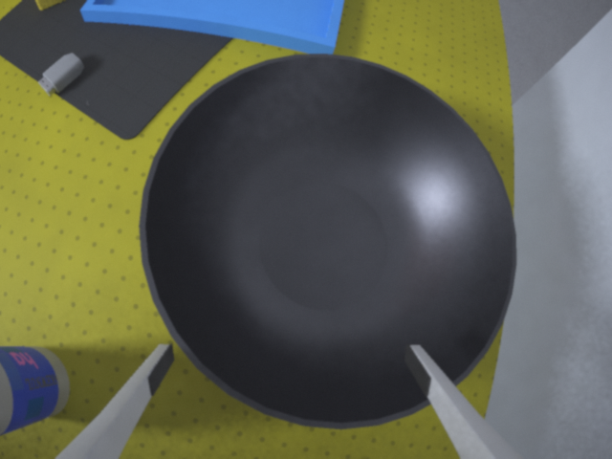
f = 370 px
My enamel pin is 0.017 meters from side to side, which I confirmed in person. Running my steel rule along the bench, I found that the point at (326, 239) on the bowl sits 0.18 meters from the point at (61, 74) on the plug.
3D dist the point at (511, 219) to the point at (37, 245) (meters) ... 0.228
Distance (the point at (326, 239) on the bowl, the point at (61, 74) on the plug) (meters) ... 0.18
